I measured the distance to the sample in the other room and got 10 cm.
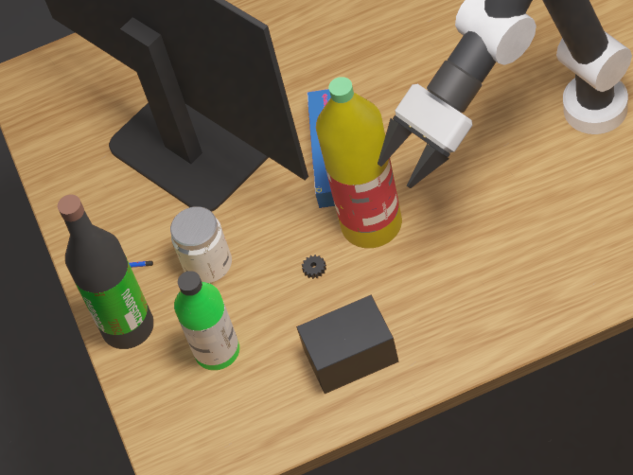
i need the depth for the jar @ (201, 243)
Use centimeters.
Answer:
Approx. 234 cm
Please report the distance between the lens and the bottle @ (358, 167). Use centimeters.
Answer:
Approx. 225 cm
